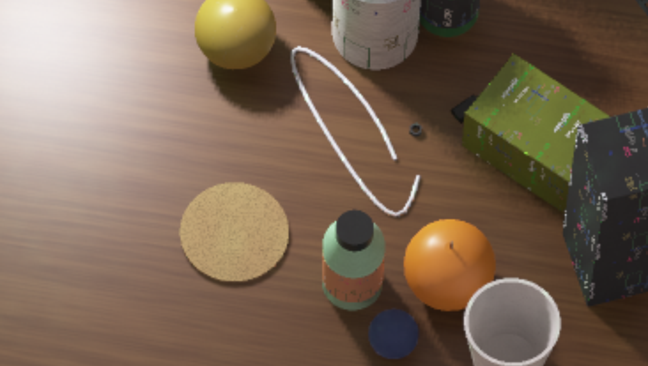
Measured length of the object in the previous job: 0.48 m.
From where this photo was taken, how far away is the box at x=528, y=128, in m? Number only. 3.64
